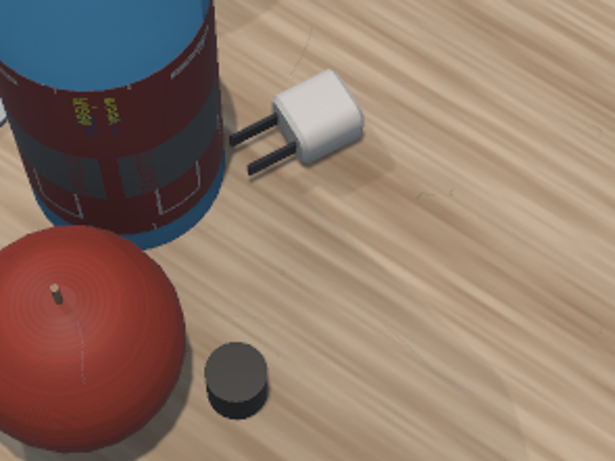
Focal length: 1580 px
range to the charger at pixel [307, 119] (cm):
53.5
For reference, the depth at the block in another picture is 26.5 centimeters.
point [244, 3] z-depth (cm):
57.7
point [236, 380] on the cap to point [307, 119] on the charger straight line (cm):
9.5
